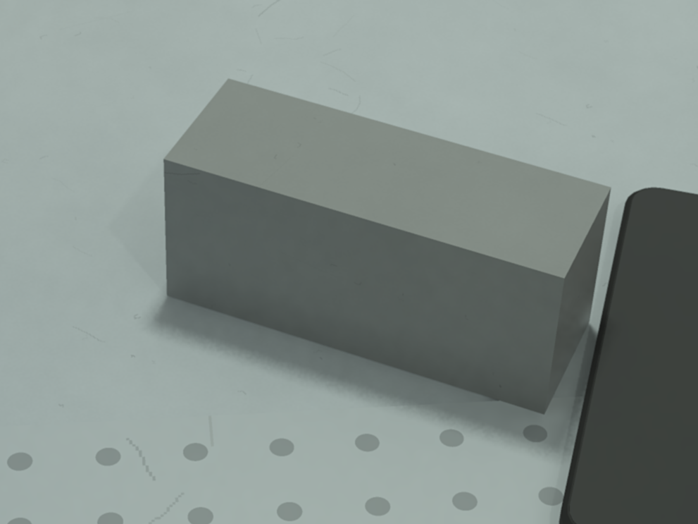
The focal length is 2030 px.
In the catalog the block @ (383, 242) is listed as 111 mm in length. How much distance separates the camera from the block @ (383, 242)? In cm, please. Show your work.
Real size ≈ 11.1 cm, as given
Edge pixels: (164, 183), (591, 304)
Size in the image = √((591 - 164)² + (304 - 183)²) = 444 px
Distance from the camera = focal length × real size / size in the image = 2030 × 11.1 / 444 = 50.8 cm
